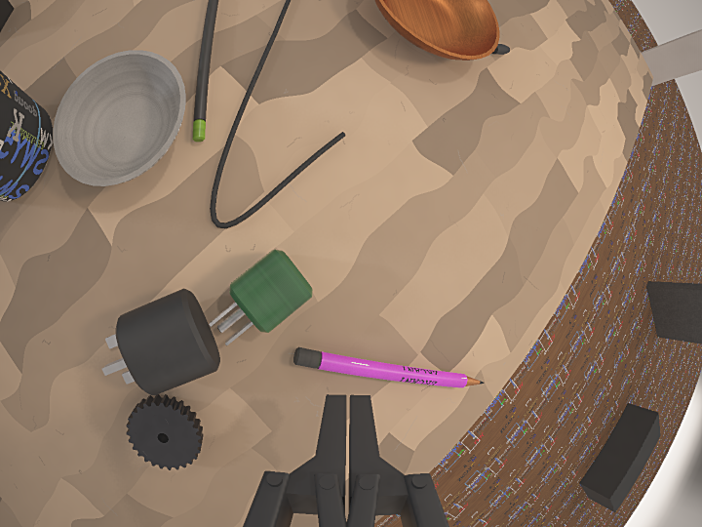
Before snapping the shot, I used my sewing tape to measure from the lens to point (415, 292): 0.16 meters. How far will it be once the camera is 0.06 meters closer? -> 0.1 meters
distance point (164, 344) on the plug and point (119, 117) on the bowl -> ~0.1 meters
